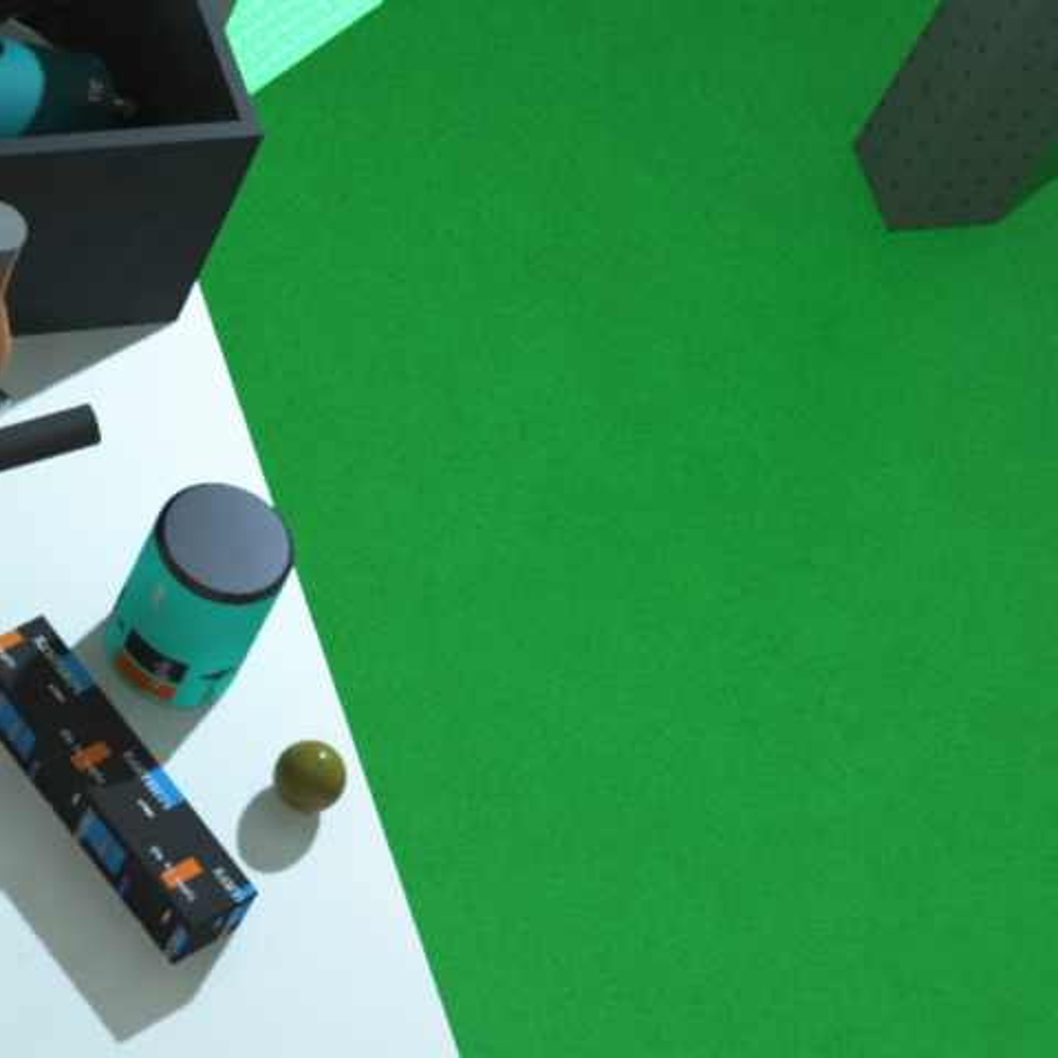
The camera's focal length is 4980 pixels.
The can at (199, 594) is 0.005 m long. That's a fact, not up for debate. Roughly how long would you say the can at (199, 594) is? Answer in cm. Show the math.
0.005 m can't be right, so I'll go by the picture.
Distance from the camera ~ 256.2 cm
Endpoints: (148, 696), (250, 491)
Size in the image = sqrt((250 - 148)**2 + (696 - 491)**2) = 229 px
Physical size = distance from the camera * size in the image / focal length = 256.2 * 229 / 4980 = 11.8 cm
